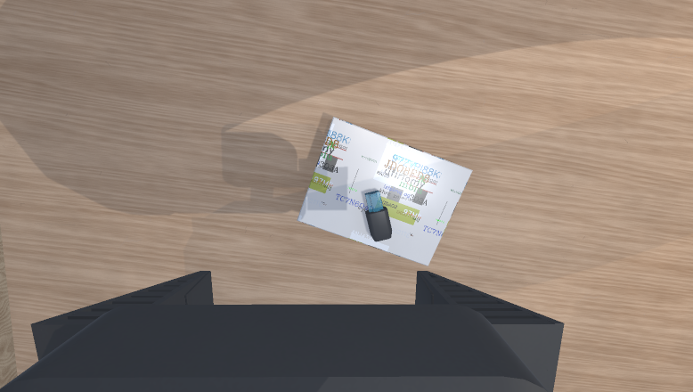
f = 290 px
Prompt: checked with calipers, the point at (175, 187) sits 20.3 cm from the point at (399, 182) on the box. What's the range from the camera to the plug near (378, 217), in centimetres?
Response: 23.5

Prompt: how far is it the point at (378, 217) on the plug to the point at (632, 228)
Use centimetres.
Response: 26

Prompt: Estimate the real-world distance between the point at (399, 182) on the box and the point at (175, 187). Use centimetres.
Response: 20.3

